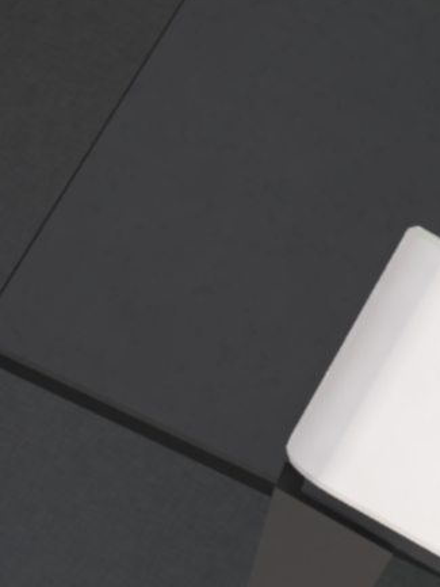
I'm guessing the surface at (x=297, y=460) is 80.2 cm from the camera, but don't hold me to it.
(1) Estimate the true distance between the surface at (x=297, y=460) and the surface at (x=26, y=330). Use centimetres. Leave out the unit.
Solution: 24.7
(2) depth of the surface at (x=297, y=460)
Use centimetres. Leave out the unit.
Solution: 27.2
